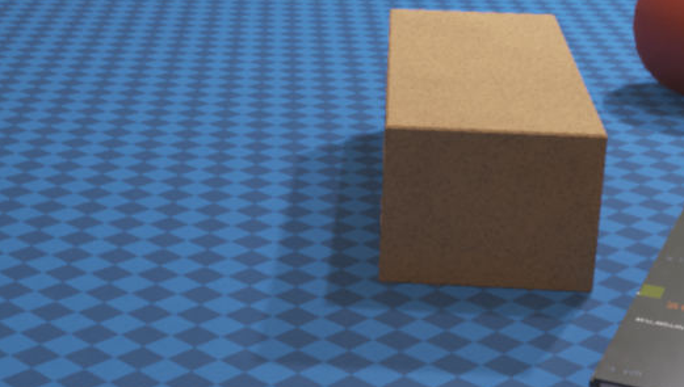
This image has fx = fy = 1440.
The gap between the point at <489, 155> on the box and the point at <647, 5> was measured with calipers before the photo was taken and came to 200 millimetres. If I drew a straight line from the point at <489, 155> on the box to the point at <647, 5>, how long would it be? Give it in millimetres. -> 200
